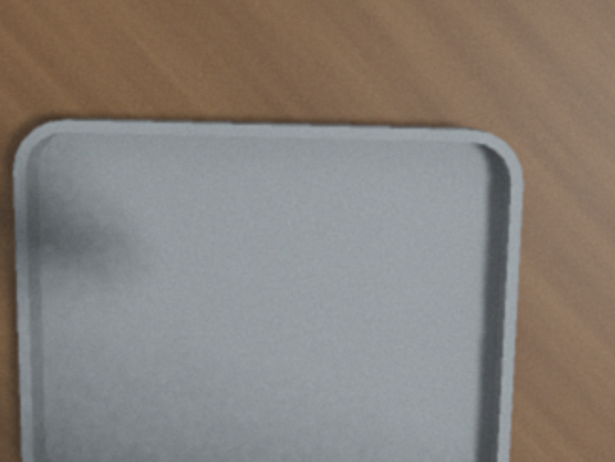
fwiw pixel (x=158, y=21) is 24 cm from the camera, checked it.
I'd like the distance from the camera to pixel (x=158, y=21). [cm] 24 cm
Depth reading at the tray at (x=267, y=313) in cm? about 25.1 cm
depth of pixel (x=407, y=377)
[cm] about 25.2 cm
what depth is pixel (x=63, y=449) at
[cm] about 26.2 cm
